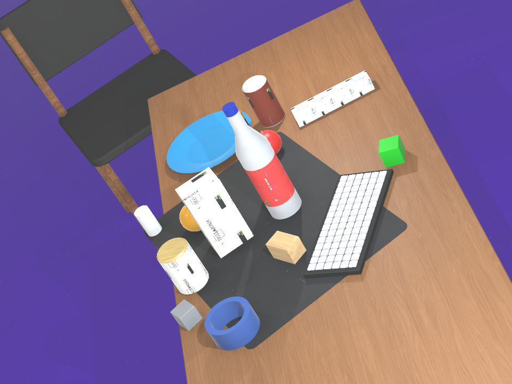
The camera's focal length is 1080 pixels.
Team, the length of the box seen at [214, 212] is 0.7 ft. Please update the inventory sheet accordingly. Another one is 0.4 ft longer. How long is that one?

1.1 ft

